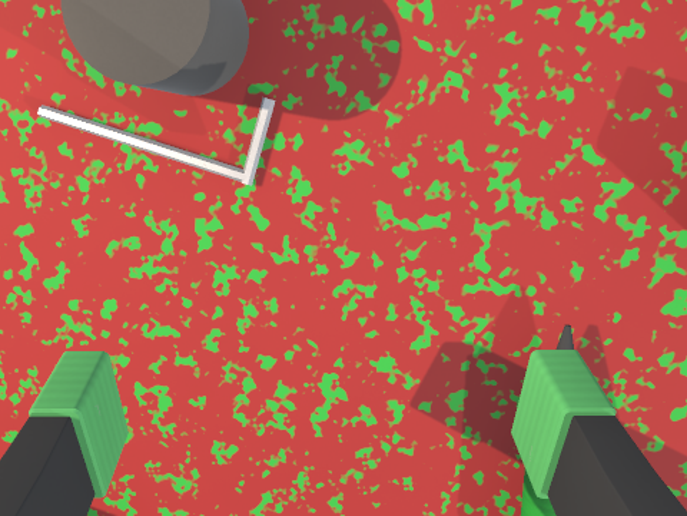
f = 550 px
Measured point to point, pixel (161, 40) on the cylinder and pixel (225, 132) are 1.8 in apart.
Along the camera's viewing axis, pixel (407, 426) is 7.4 in out.
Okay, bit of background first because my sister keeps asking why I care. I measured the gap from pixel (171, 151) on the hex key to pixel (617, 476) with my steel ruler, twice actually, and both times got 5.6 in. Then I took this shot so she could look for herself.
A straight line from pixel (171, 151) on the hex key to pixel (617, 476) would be 5.6 in long.
